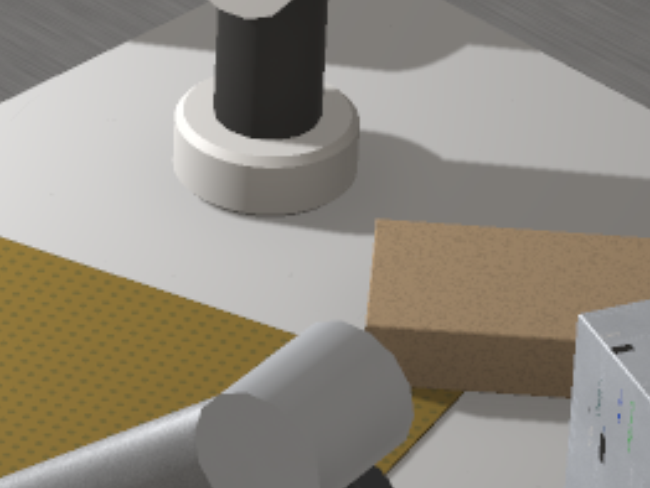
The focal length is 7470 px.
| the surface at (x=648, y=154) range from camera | 373 centimetres. |
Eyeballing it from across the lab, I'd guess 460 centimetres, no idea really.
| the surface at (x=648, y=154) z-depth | 373 centimetres. |
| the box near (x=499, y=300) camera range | 355 centimetres. |
